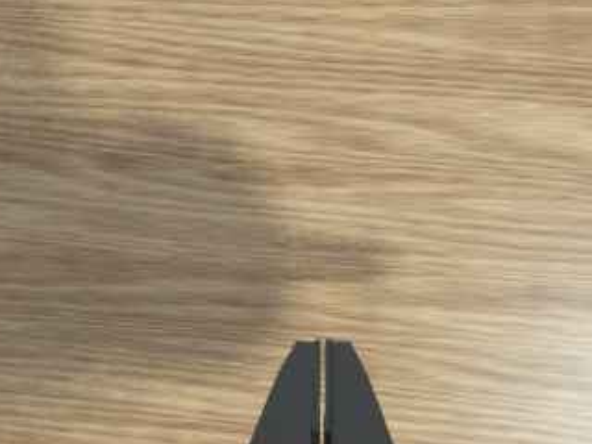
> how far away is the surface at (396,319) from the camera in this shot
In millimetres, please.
Approximately 197 mm
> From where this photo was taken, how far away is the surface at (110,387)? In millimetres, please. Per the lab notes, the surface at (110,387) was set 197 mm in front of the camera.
197 mm
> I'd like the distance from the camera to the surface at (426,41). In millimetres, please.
Approximately 175 mm
